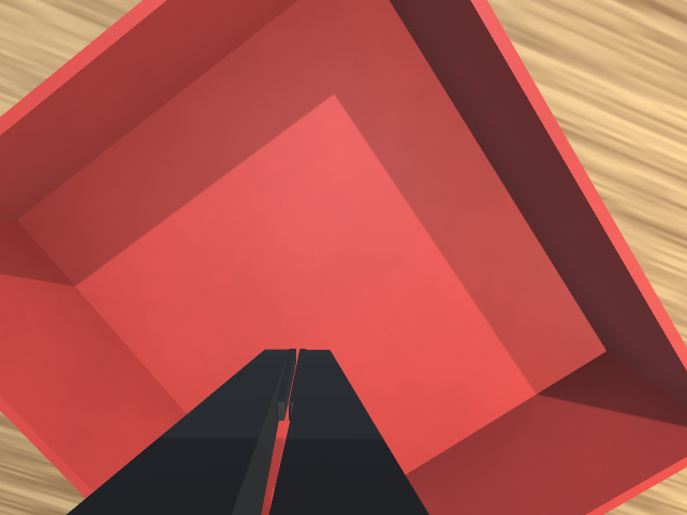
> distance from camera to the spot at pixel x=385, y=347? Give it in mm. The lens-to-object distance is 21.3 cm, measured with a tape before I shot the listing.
213 mm
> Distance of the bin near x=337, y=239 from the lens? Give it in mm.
202 mm
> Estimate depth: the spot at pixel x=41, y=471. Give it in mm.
227 mm
